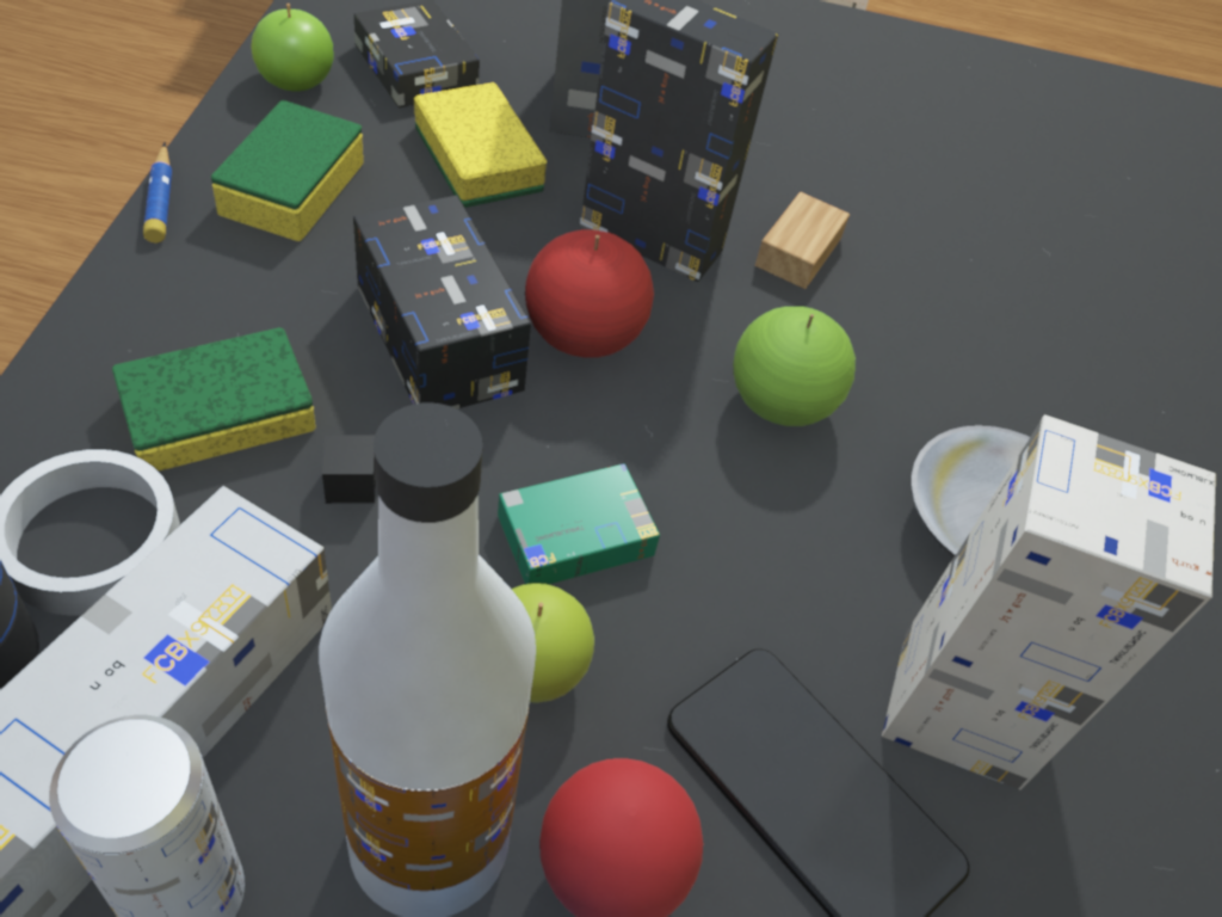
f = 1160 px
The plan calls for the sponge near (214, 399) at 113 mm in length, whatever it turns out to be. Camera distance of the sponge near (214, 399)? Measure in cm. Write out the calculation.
Real size ≈ 10.0 cm
Edges: (126, 420), (302, 375)
Size in the image = sqrt((302 - 126)^2 + (420 - 375)^2) = 182 px
Distance from the camera = focal length * real size / size in the image = 1160 * 10.0 / 182 = 63.7 cm
